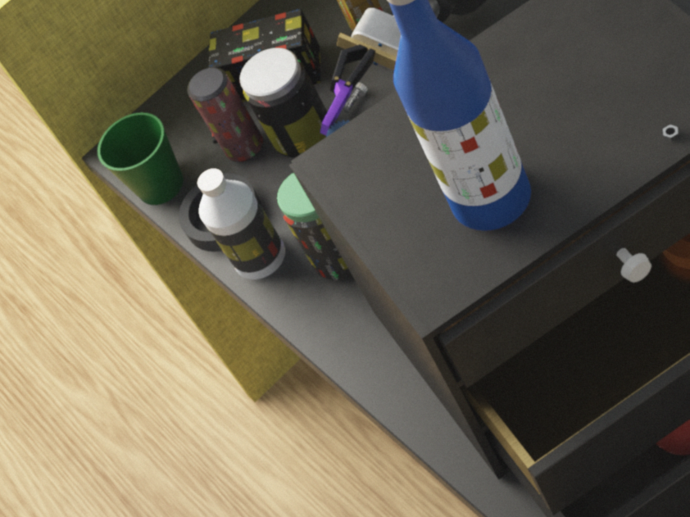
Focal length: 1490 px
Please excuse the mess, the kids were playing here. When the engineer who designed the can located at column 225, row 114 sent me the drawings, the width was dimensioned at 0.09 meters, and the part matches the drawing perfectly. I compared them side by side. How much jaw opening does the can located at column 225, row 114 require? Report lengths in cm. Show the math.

True size = 9.0 cm (given)
So the width is 9.0 cm.
